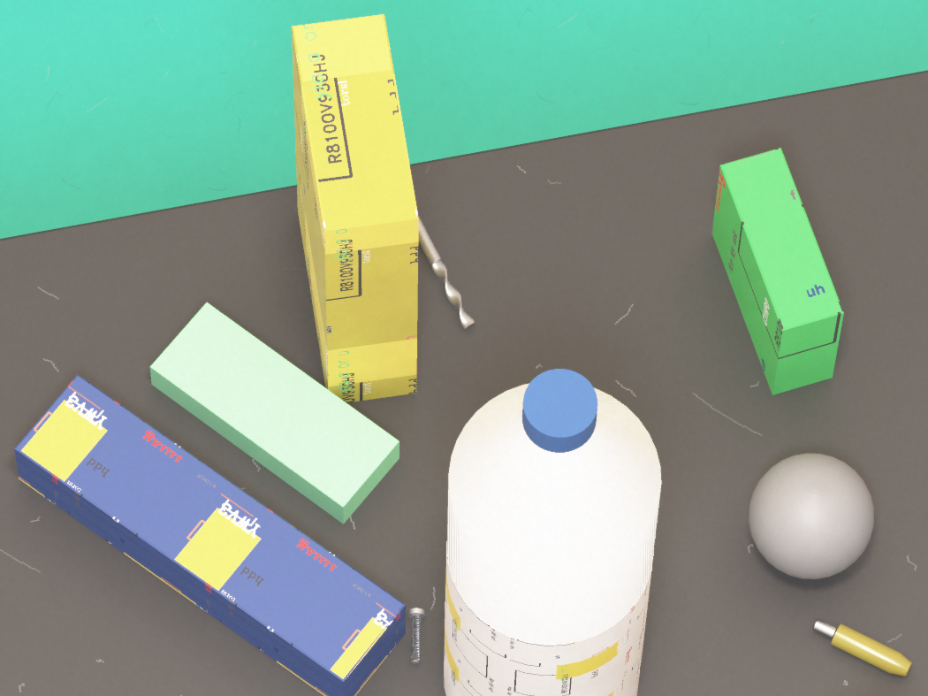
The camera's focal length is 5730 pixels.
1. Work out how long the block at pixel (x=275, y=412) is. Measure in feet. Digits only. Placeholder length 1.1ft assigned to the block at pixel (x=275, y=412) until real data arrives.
0.4
